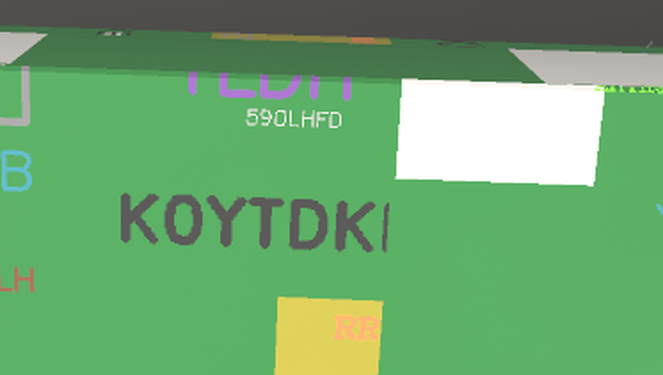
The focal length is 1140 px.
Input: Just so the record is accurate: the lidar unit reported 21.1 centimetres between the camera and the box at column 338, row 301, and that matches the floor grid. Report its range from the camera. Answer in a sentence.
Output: The answer is 21.1 centimetres.
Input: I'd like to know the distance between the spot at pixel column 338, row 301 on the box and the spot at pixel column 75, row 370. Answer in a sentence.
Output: It comes to 5.2 centimetres.
